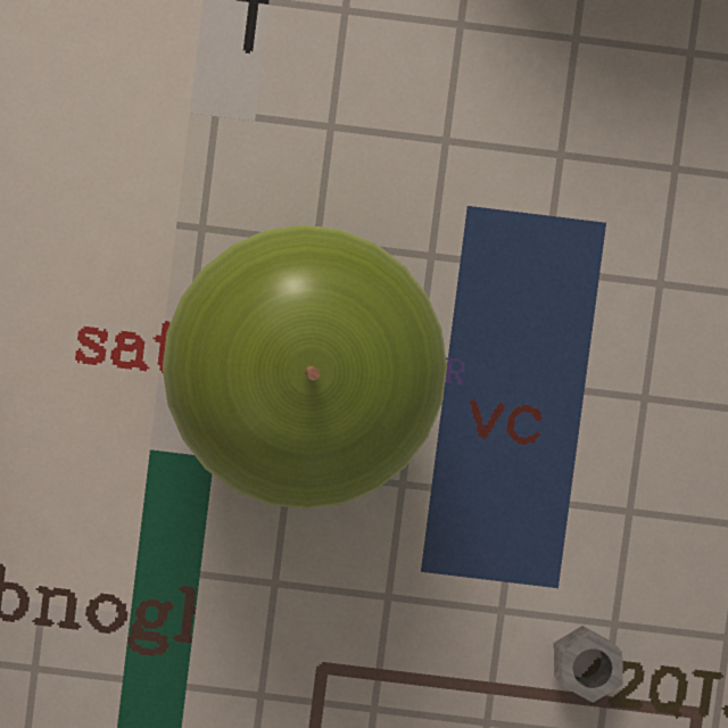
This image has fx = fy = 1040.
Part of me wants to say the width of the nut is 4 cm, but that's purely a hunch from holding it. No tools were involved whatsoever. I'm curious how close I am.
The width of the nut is 2 cm.
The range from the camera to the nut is 28 cm.
